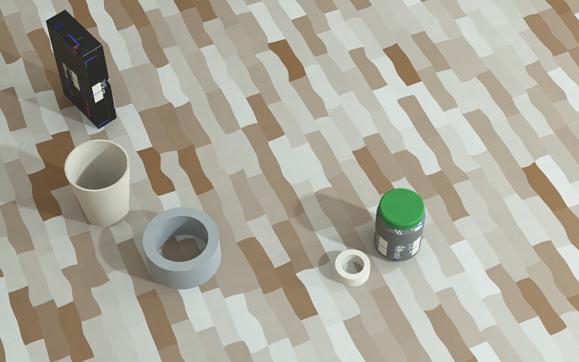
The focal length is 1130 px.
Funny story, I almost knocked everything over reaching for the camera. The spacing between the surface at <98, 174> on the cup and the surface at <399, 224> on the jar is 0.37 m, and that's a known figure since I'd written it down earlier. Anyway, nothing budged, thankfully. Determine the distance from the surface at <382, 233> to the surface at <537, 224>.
Roughly 0.2 m
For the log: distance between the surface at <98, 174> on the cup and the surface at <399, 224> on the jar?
0.37 m
